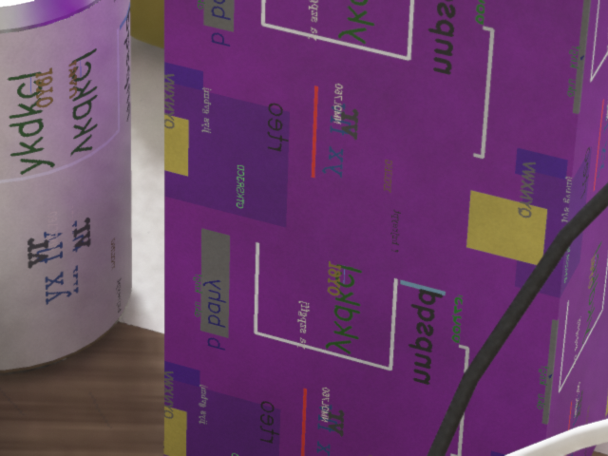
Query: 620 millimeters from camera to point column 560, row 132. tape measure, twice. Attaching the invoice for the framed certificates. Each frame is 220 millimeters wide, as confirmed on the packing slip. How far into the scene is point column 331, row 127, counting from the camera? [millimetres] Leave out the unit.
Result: 642
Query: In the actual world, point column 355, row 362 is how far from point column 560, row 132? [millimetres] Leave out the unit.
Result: 88
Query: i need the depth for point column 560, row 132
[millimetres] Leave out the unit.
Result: 620
